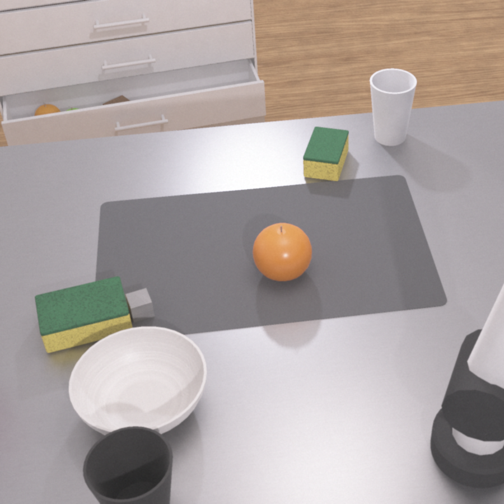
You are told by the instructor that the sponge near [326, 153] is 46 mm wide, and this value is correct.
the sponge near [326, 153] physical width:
46 mm
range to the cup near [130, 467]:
691 mm
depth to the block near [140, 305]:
821 mm
